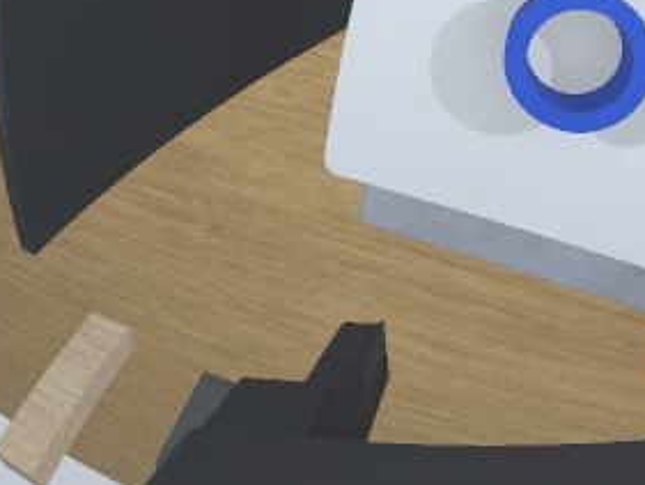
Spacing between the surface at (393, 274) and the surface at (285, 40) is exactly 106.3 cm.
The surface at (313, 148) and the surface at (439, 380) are 106.5 cm apart.
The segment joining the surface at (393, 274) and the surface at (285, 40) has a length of 106.3 cm.
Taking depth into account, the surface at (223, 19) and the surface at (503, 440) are 211 cm apart.
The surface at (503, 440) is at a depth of 206.7 cm.
